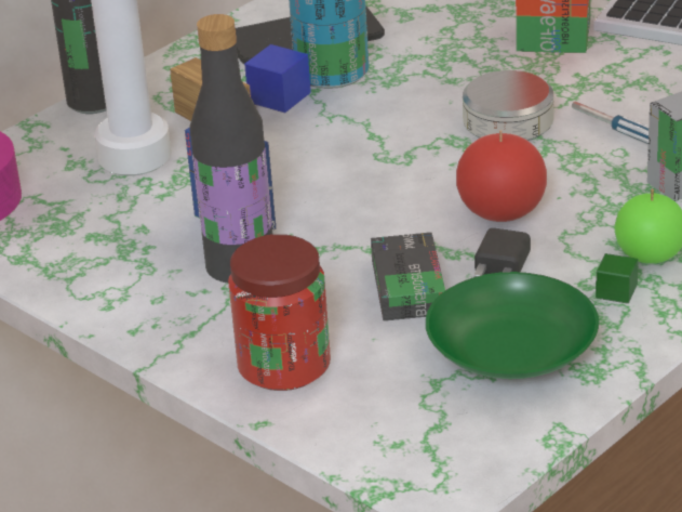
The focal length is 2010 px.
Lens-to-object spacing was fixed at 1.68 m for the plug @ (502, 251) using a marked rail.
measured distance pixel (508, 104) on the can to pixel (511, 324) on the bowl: 0.3 m
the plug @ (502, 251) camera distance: 1.68 m
